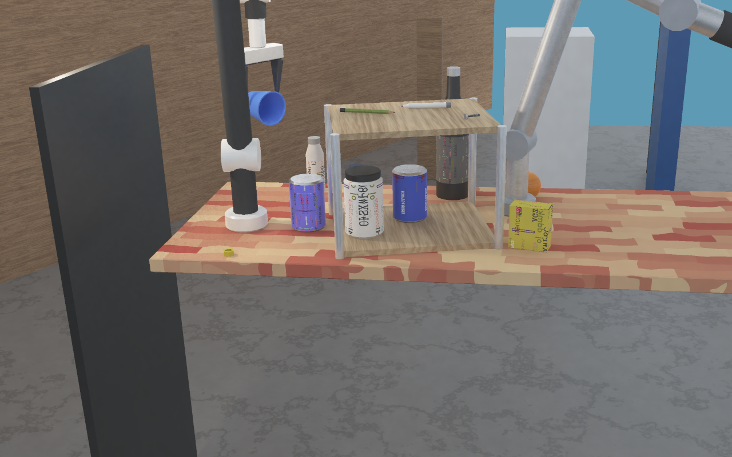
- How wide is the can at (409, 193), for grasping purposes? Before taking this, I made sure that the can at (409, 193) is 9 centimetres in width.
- The span of the can at (409, 193) from edge to edge is 9 centimetres.
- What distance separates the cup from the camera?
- The depth of the cup is 278 centimetres.
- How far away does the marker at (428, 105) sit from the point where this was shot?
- Measured from the camera, the marker at (428, 105) is 219 centimetres away.
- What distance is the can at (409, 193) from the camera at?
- The scene depth at the can at (409, 193) is 221 centimetres.
